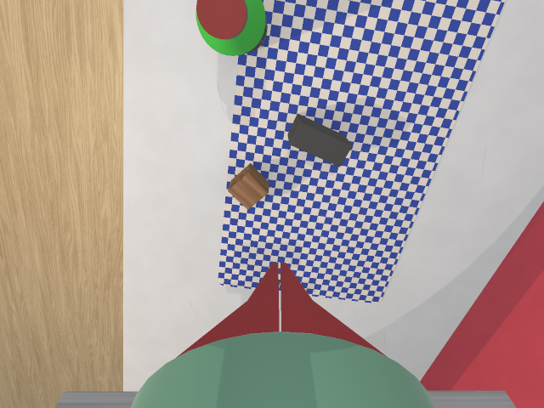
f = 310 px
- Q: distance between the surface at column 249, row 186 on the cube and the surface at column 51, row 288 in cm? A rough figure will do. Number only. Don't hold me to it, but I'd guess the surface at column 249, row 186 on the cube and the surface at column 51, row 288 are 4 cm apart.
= 181
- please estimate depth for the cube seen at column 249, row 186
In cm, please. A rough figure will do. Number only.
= 37
